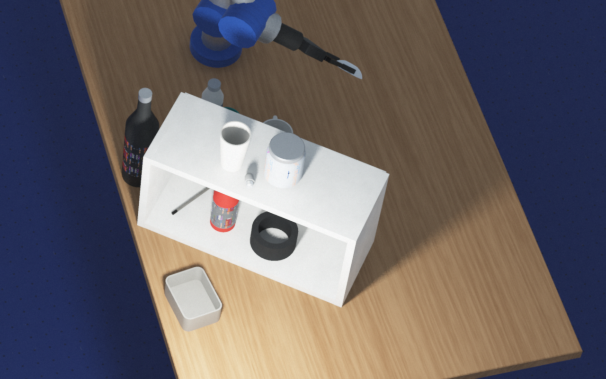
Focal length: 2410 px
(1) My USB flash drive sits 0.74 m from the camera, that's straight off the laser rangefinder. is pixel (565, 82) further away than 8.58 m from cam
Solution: no
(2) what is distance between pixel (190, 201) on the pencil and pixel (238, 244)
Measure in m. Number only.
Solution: 0.16
